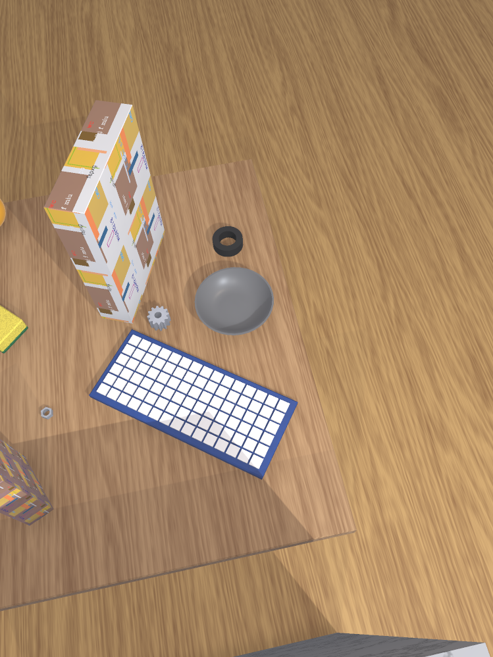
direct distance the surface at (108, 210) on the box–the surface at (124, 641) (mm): 1064
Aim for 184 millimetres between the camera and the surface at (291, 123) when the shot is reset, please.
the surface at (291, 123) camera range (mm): 2118
